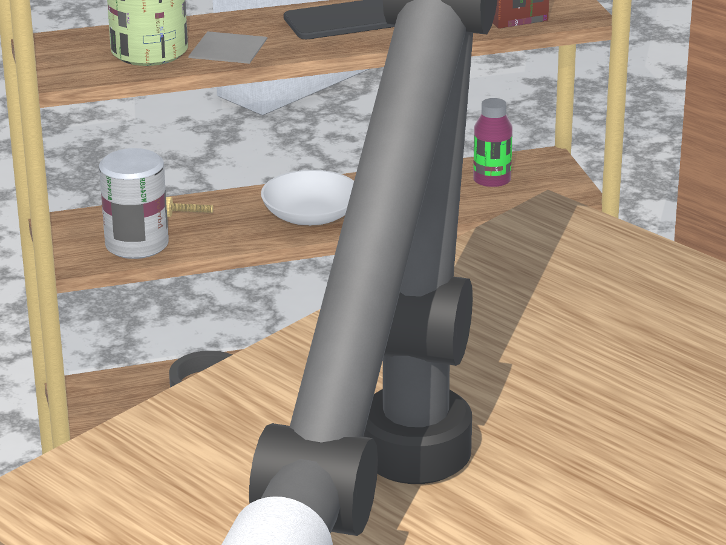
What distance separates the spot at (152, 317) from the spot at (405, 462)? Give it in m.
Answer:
2.007
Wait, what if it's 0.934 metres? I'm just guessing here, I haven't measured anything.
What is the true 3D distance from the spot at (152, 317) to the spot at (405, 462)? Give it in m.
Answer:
2.007
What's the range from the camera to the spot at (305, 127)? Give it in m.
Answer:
3.841
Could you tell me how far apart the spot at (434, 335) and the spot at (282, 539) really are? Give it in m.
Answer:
0.244
